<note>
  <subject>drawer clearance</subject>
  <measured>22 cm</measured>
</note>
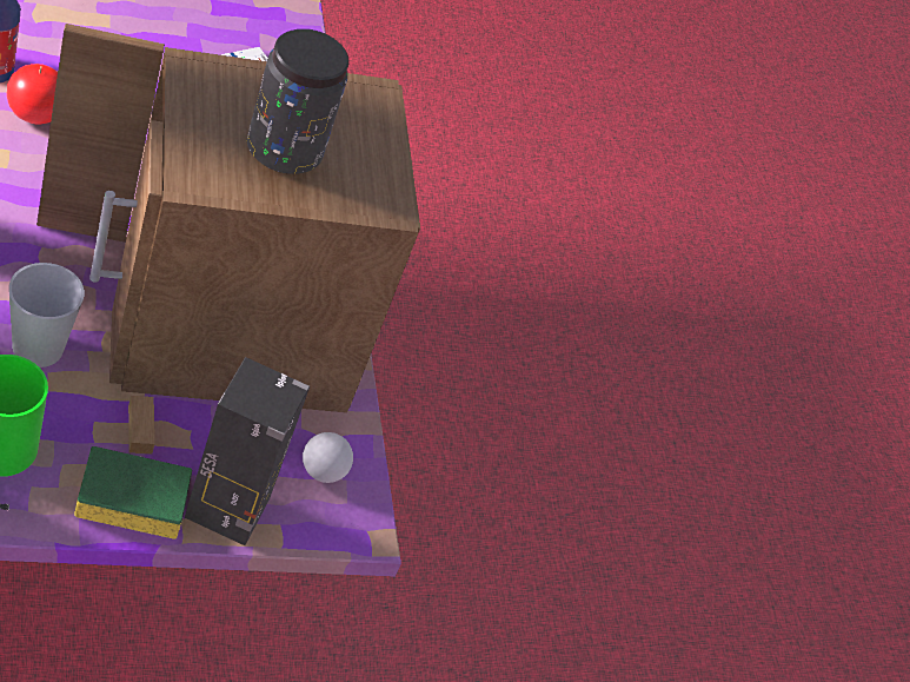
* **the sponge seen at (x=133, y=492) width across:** 8 cm.
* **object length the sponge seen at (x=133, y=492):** 11 cm.
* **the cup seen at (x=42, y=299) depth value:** 183 cm.
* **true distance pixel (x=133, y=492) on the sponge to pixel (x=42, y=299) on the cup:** 27 cm.
